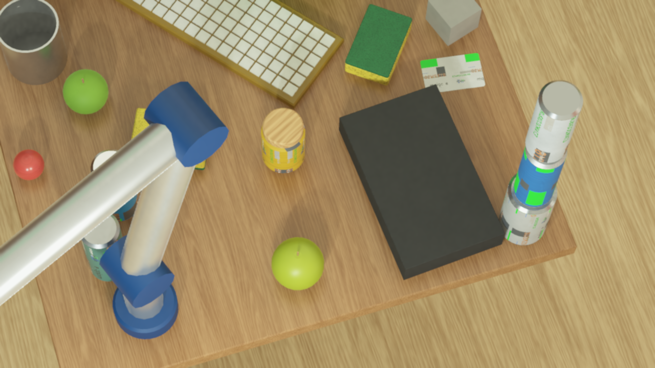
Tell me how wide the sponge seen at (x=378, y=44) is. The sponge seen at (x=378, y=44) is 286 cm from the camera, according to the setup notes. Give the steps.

Distance ≈ 286.0 cm (your figure)
Endpoints: (356, 35), (400, 53)
Size in the image = √((400 - 356)² + (53 - 35)²) = 48 px
Focal length ≈ 1720 px
True size = distance × size in the image / focal length = 286.0 × 48 / 1720 = 8.0 cm
